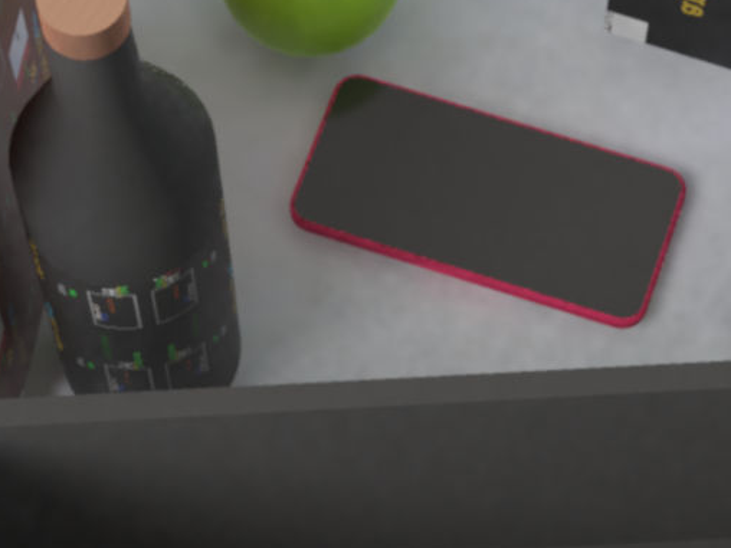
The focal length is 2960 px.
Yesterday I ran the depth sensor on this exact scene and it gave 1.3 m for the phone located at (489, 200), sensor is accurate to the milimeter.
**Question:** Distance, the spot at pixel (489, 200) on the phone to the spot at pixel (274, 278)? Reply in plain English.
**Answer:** The straight-line distance between the spot at pixel (489, 200) on the phone and the spot at pixel (274, 278) is 0.1 m.

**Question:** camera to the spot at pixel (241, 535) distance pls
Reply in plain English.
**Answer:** The spot at pixel (241, 535) is at a depth of 1.21 m.

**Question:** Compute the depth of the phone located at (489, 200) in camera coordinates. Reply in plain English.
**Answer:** The phone located at (489, 200) has a depth from the camera of 1.3 m.

